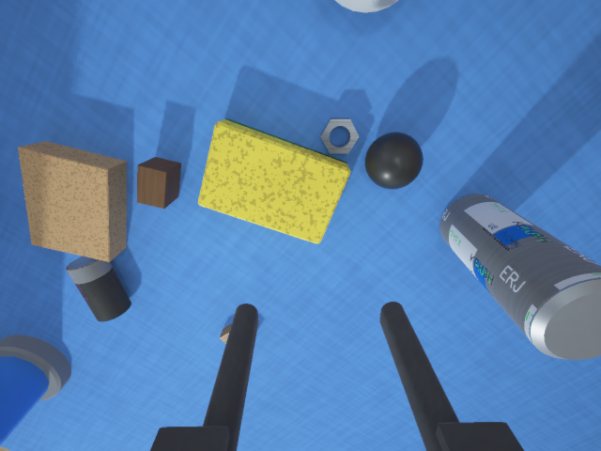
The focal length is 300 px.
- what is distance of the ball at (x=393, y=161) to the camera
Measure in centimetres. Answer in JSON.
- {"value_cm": 21}
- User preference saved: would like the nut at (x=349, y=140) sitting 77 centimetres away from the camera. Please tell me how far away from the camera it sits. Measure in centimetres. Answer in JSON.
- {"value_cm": 24}
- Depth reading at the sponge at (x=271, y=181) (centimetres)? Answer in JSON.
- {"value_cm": 24}
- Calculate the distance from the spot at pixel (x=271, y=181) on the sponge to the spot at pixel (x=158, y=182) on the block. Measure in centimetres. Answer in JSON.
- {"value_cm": 9}
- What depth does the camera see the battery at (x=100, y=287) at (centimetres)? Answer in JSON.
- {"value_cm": 28}
